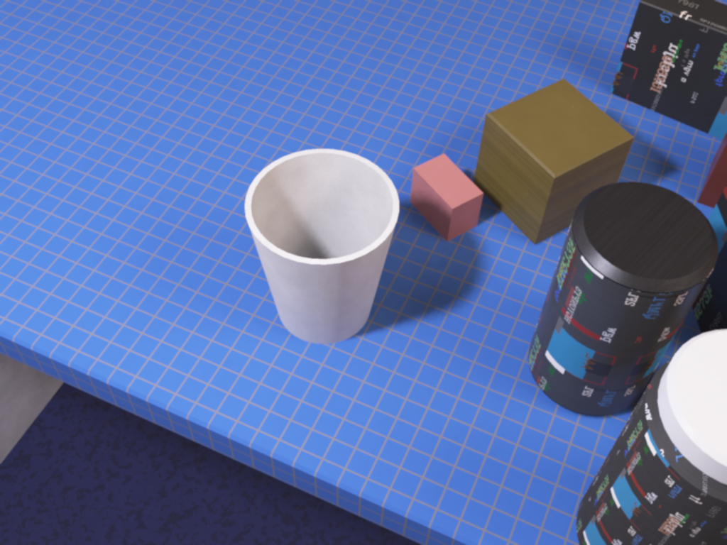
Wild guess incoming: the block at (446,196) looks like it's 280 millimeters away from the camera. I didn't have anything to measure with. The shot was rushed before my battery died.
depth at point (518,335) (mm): 498
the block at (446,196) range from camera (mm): 520
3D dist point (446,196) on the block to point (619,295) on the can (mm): 164
